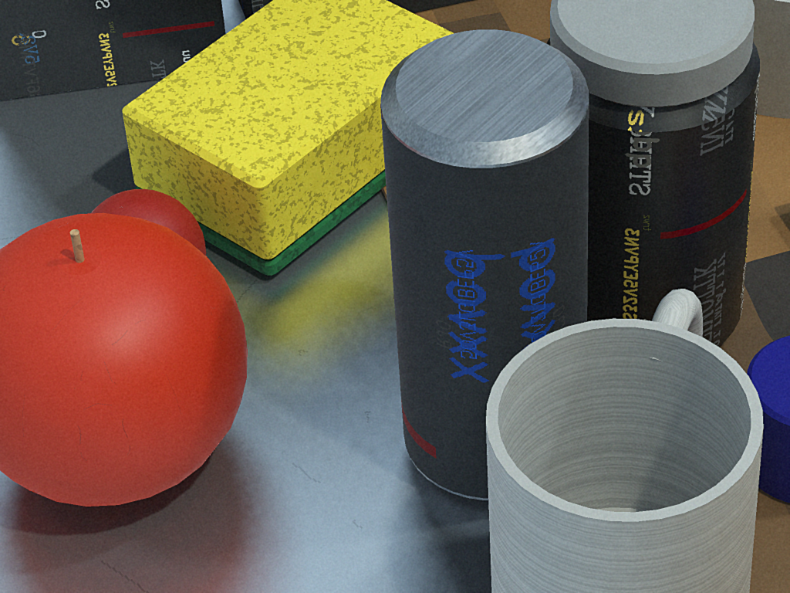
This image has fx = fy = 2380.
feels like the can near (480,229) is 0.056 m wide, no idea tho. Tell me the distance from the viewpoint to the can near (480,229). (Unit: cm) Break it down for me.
Actual span ≈ 5.2 cm
Edge pixels: (392, 264), (587, 264)
Span in pixels = 587 - 392 = 195 px
Distance from the camera = focal length × actual span / span in pixels = 2380 × 5.2 / 195 = 63.5 cm
